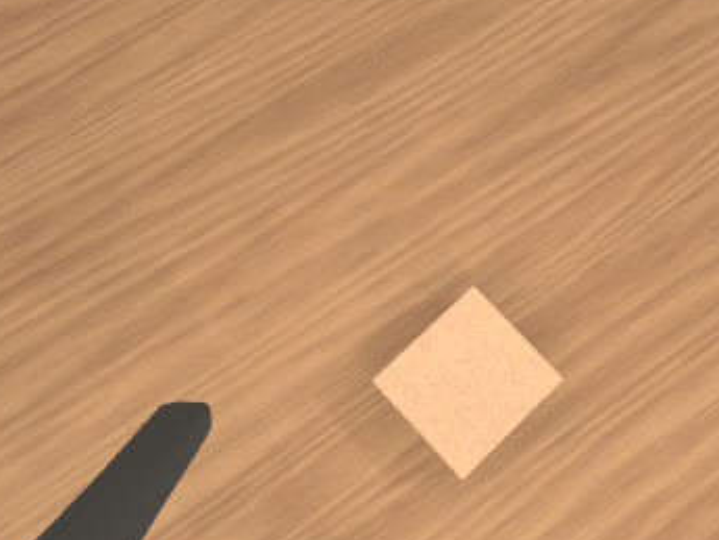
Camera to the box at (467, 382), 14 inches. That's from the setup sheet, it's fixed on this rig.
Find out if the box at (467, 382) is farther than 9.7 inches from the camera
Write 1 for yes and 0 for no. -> 1
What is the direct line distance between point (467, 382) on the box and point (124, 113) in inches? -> About 11.5 inches
